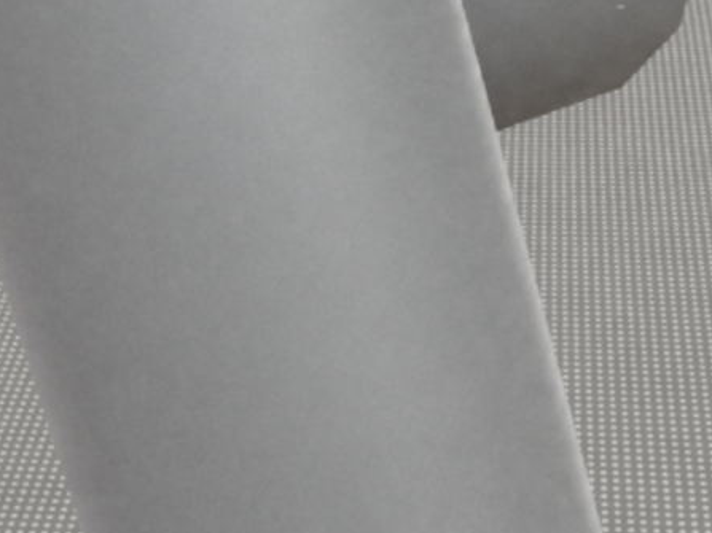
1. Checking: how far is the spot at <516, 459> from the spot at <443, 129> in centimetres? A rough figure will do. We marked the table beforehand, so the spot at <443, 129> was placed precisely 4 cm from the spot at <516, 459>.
4
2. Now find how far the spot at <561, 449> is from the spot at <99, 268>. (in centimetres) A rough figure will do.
6
